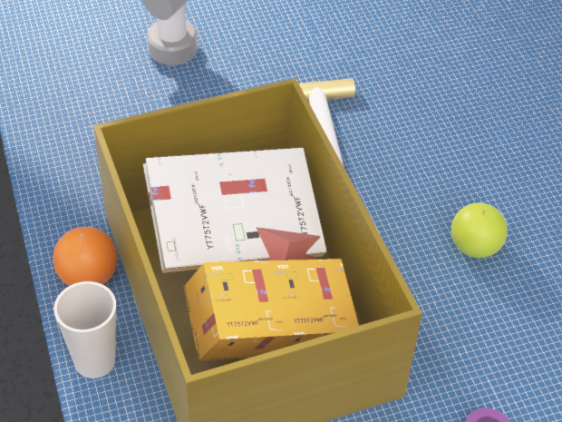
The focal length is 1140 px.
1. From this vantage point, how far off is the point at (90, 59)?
The camera is 1.696 metres from the point at (90, 59).
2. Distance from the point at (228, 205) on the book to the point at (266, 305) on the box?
That's roughly 0.153 metres.
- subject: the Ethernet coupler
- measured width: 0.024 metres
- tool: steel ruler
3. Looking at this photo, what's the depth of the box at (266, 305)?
Estimated at 1.245 metres.
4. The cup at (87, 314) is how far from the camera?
Maybe 1.33 metres.
